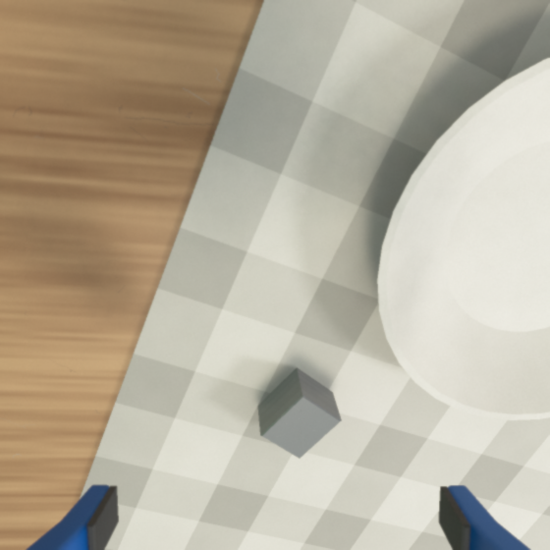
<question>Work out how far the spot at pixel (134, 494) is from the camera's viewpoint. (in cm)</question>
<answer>Approx. 22.9 centimeters.</answer>
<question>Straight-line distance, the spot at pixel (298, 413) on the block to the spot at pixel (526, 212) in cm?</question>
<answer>Approx. 11.5 centimeters.</answer>
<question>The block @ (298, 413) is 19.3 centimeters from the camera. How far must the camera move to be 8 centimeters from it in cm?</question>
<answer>11.3 centimeters.</answer>
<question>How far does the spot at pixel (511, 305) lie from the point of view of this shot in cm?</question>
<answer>Approx. 19.8 centimeters.</answer>
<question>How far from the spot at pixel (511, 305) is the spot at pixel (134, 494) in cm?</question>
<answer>Approx. 18.7 centimeters.</answer>
